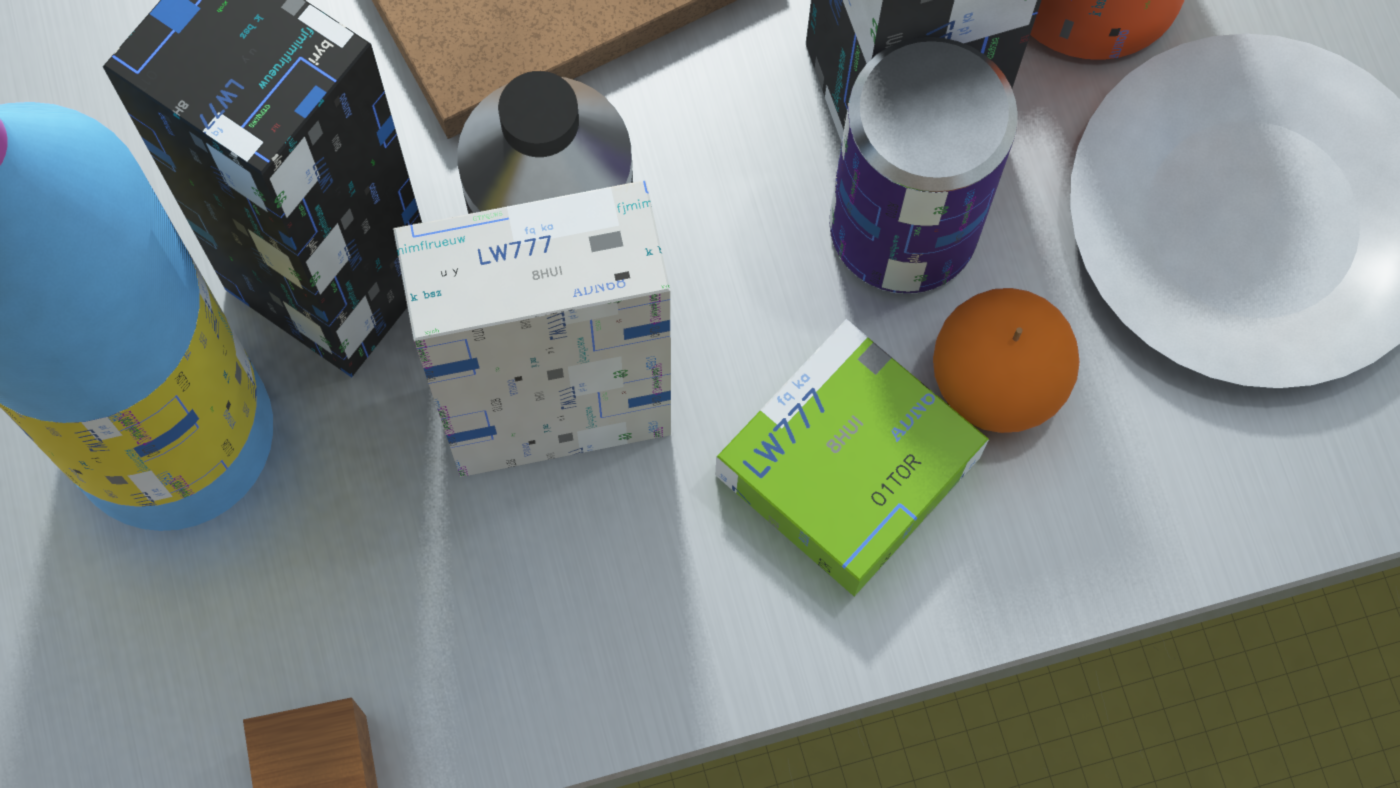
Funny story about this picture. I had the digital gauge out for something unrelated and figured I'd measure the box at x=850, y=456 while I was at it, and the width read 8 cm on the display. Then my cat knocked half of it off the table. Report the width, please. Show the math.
Actual size = 8.0 cm (given)
So the width is 8.0 cm.
